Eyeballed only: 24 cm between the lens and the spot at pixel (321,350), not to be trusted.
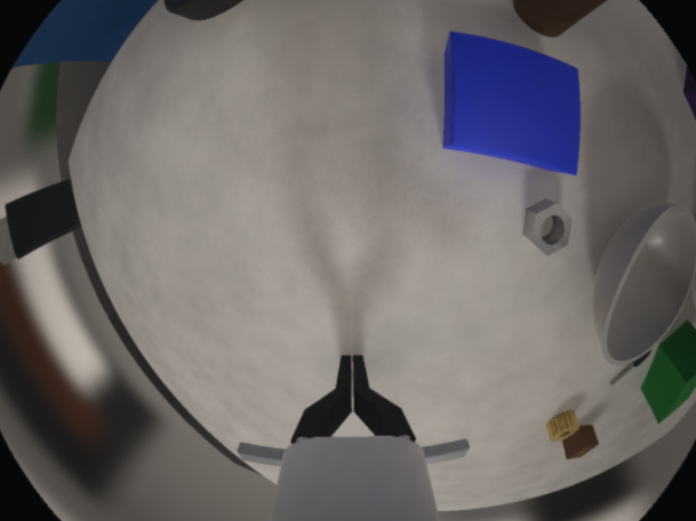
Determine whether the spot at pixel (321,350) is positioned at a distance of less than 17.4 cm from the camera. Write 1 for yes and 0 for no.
1
